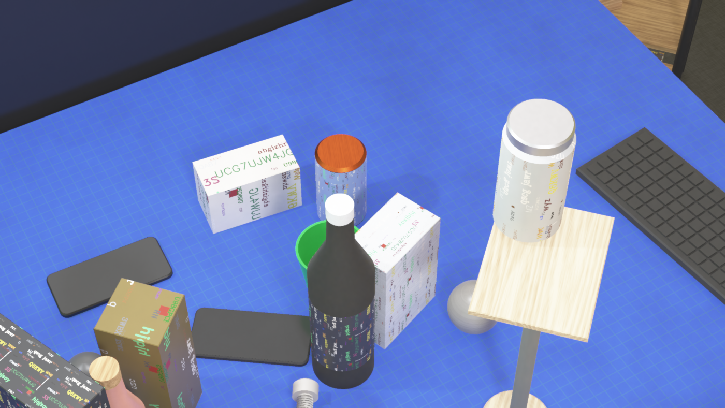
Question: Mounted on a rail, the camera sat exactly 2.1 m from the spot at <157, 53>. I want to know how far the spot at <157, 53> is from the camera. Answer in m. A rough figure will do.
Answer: No need to estimate: it's 2.1 m.

